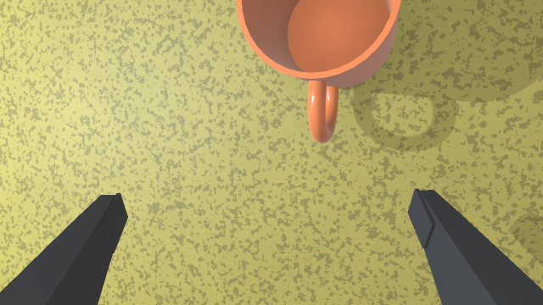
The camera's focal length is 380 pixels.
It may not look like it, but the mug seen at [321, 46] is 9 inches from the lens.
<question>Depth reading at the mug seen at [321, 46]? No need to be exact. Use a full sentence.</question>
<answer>In camera coordinates, the mug seen at [321, 46] has a depth of 9 inches.</answer>
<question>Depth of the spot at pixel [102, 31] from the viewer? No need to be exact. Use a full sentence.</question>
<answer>Seen from the camera, the spot at pixel [102, 31] lies at a depth of 11 inches.</answer>
